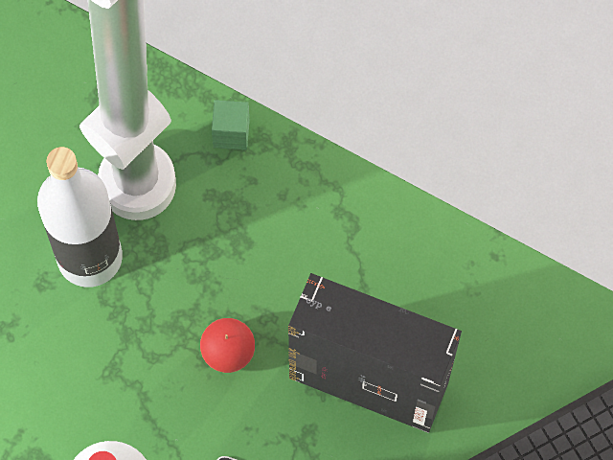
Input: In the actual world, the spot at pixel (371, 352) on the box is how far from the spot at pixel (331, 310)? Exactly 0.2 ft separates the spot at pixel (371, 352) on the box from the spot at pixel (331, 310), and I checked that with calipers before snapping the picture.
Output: 0.2 ft
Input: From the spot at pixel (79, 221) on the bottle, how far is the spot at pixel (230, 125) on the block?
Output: ~0.9 ft
